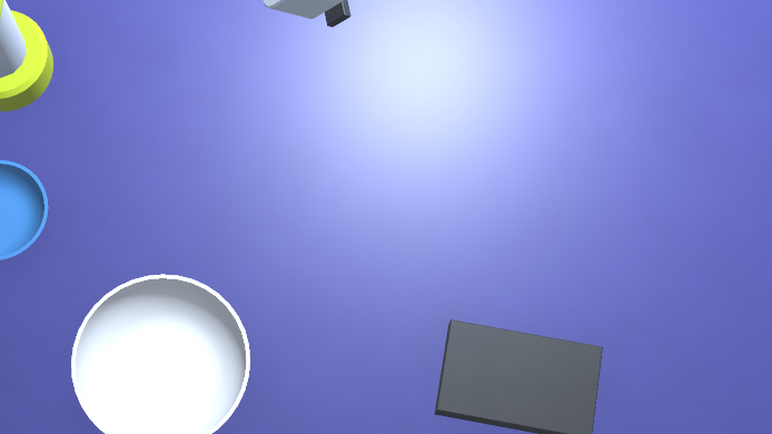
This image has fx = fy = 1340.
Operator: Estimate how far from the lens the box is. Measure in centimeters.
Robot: 102.4 centimetres
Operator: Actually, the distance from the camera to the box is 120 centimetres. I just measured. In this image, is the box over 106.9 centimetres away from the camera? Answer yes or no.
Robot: yes
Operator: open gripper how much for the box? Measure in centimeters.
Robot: 8.7 centimetres
